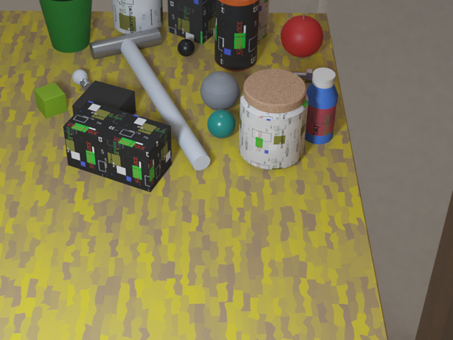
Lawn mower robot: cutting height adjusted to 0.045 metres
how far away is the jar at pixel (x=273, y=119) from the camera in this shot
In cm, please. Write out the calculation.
Actual size ≈ 8.7 cm
Edges: (239, 116), (306, 122)
Size in pixels = √((306 - 239)² + (122 - 116)²) = 67 px
Focal length ≈ 890 px
Depth = focal length × actual size / size in pixels = 890 × 8.7 / 67 = 115.6 cm
